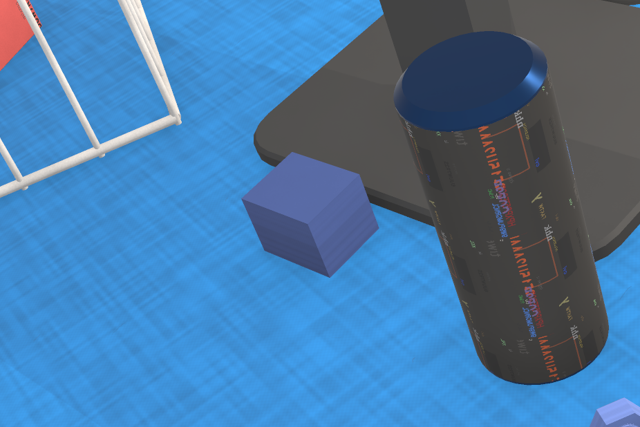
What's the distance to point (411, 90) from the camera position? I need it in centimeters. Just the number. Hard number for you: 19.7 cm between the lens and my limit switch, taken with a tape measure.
43.7
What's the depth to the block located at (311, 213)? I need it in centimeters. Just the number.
57
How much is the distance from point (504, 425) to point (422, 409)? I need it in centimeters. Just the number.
3.5
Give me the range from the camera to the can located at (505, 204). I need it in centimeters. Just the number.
43.9
